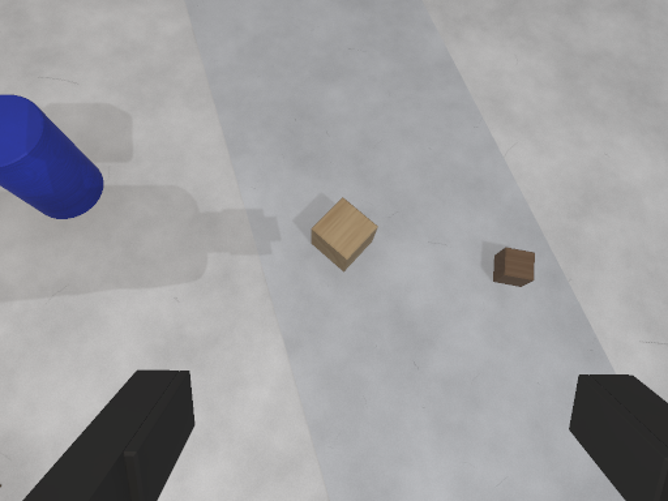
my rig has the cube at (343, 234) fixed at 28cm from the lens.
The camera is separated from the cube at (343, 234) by 28cm.
